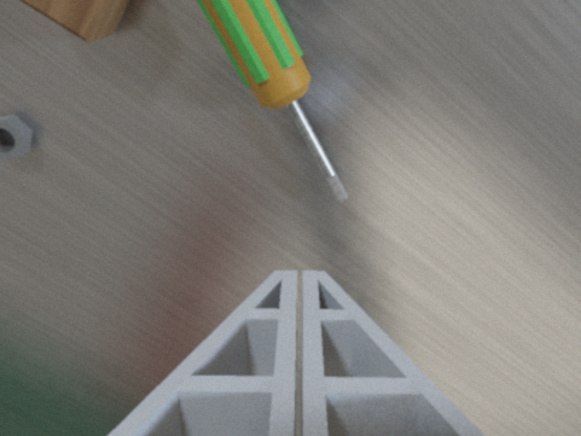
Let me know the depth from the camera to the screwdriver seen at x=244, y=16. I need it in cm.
13.5 centimeters
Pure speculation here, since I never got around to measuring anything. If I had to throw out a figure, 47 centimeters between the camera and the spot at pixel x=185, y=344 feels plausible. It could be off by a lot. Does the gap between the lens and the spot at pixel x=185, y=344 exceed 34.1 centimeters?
no
